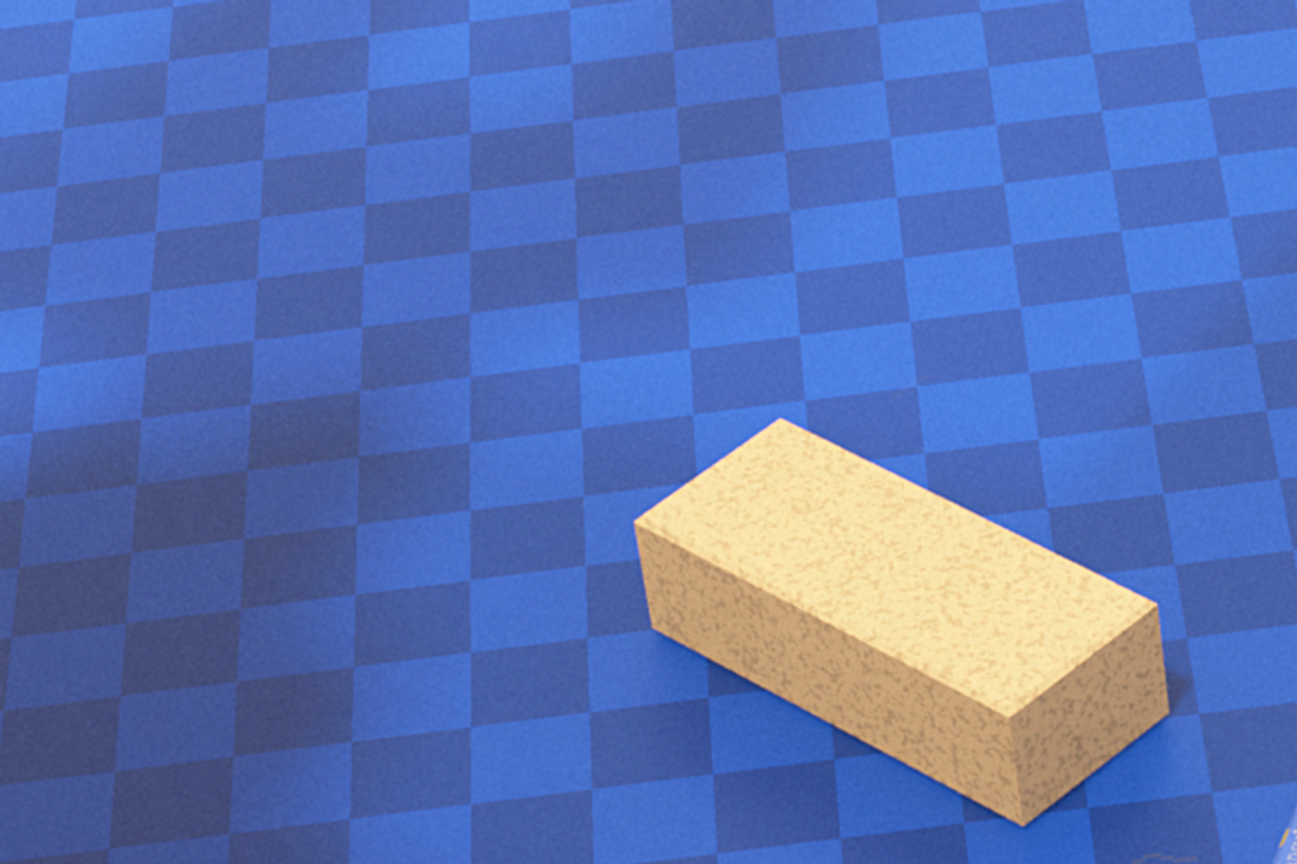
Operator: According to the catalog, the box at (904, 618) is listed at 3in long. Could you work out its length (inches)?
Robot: 3
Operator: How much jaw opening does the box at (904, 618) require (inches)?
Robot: 1.4
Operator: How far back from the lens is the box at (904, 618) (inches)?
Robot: 30.4
